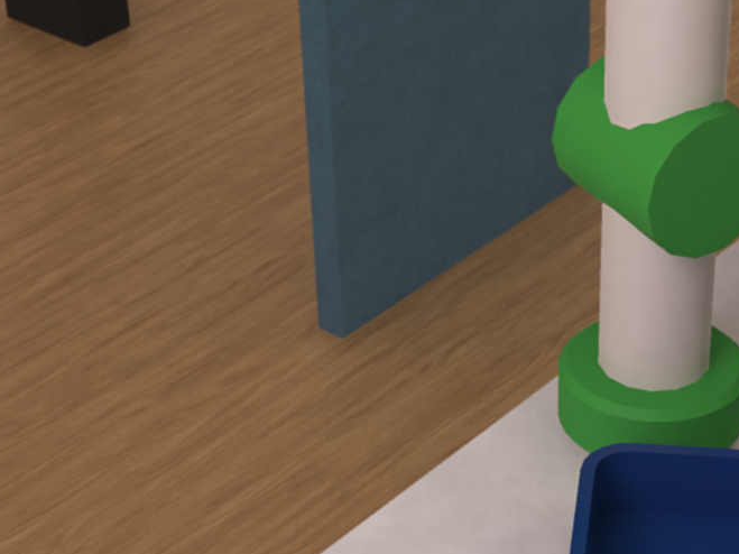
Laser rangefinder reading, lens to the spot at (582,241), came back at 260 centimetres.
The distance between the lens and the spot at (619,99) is 80.6 centimetres.
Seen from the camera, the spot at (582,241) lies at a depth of 260 centimetres.
